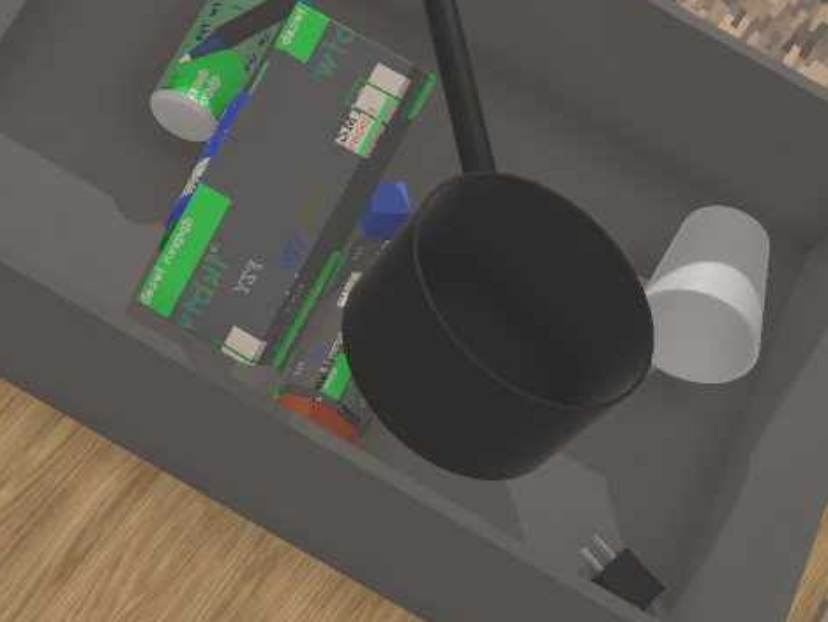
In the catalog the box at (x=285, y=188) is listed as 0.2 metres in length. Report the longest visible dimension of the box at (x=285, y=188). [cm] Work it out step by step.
True span = 20.0 cm, as given
There's nothing to calculate: the length is 20.0 cm.
